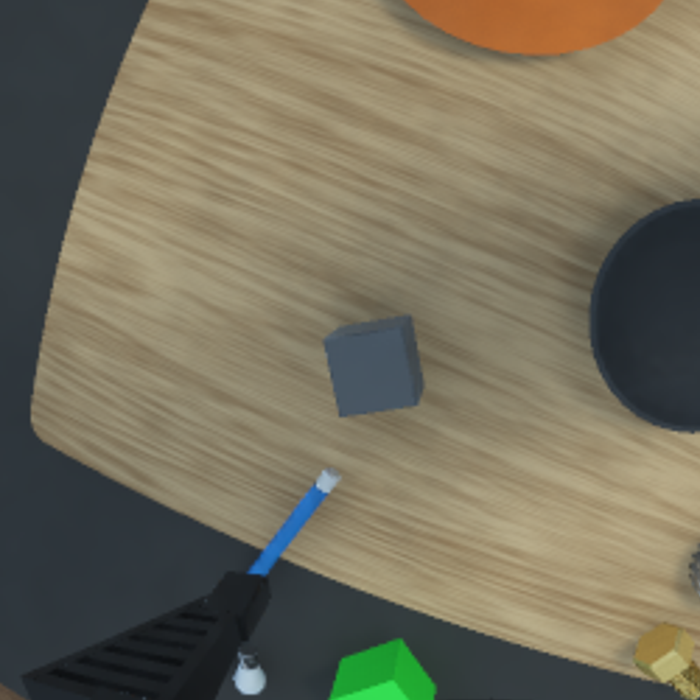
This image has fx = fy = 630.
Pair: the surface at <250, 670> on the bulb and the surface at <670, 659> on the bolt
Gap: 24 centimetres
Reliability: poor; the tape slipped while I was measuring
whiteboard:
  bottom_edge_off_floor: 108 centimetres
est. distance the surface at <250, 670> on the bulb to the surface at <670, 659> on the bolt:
25 centimetres
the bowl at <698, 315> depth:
27 centimetres
